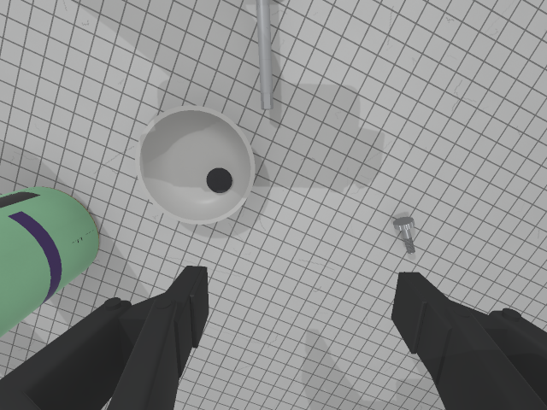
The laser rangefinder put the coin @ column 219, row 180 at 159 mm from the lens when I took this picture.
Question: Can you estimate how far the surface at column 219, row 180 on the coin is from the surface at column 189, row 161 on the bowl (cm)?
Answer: 1.9 cm.

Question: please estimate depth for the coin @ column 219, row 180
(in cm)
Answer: 15.9 cm.

